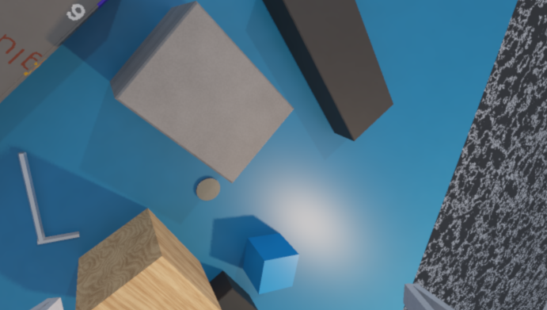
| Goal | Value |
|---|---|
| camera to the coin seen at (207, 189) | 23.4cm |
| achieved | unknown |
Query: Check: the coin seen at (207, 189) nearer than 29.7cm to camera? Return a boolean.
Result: True
